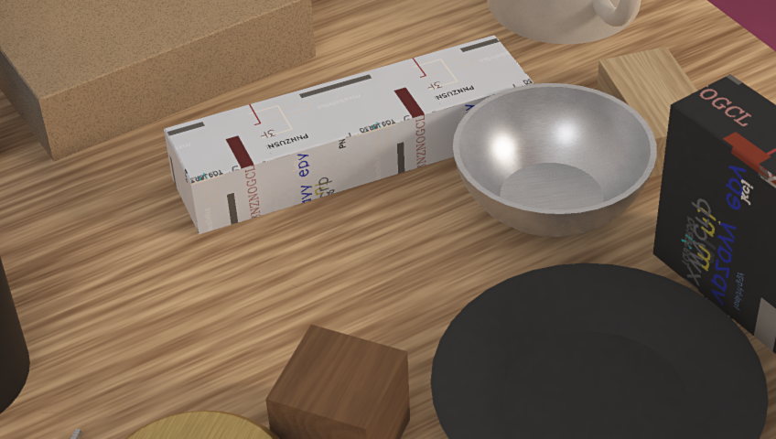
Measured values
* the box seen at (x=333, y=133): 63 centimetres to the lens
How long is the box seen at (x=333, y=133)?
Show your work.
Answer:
Distance from the camera ≈ 63.0 cm (your figure)
Endpoints: (174, 183), (532, 81)
Size in the image = sqrt((532 - 174)^2 + (183 - 81)^2) = 372 px
Focal length ≈ 1500 px
Physical size = distance from the camera * size in the image / focal length = 63.0 * 372 / 1500 = 15.6 cm
